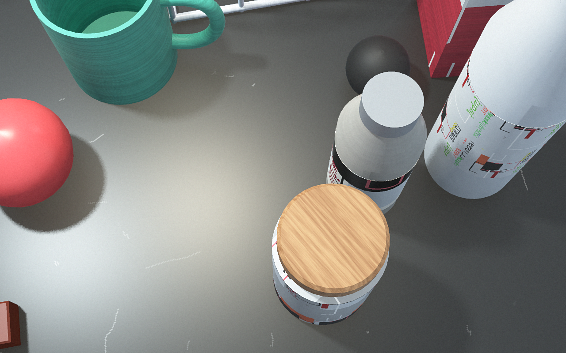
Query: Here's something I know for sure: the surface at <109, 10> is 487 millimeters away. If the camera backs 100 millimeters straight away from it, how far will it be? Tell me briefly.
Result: That comes to 587 millimeters.
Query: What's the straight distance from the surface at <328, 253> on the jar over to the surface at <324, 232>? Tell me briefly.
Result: It comes to 10 millimeters.
